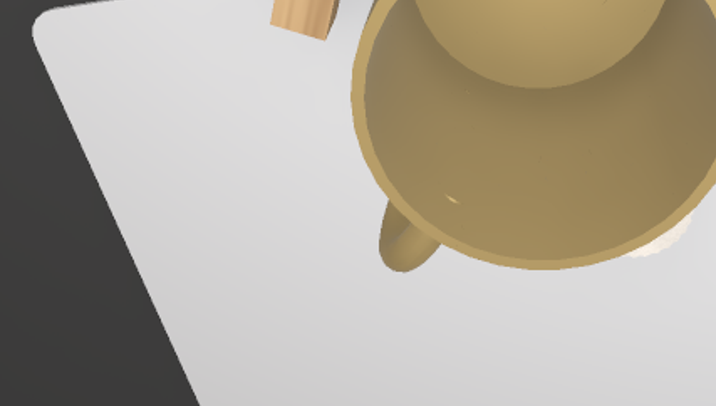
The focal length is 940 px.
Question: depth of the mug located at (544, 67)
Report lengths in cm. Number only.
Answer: 30.6

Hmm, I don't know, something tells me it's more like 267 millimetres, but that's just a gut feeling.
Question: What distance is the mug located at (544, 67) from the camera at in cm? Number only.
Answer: 30.6

